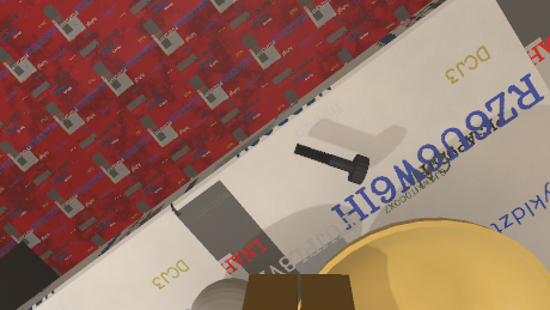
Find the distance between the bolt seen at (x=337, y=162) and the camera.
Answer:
Looks like 232 mm.
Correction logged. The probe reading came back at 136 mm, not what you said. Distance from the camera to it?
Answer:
Based on your figure, 136 mm.
